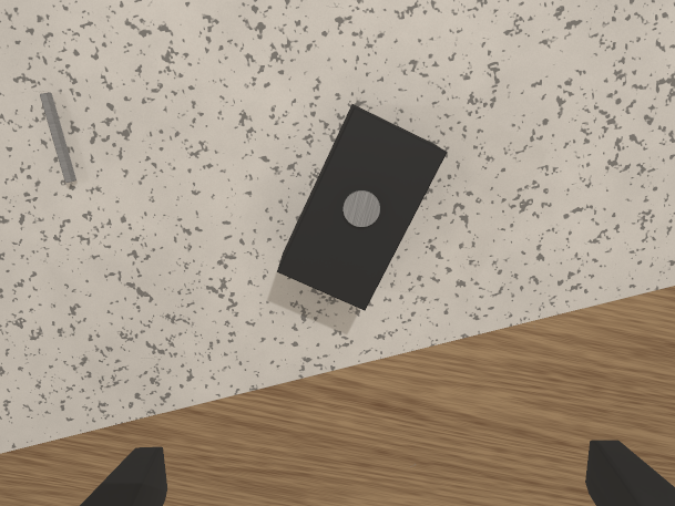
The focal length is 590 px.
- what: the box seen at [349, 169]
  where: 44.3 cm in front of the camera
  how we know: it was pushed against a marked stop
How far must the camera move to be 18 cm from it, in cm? Going by the figure you gave, it's 26.3 cm.
